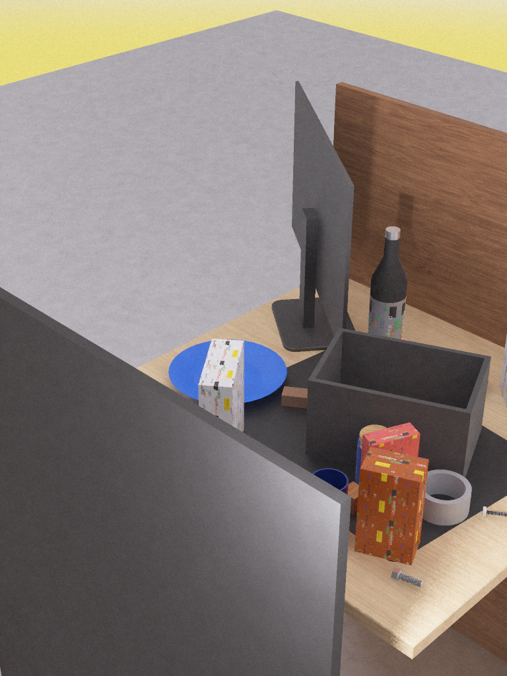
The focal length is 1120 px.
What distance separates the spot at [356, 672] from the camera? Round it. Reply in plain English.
283 centimeters.
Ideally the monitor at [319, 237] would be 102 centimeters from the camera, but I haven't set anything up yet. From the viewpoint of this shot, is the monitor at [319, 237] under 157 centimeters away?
Nope.
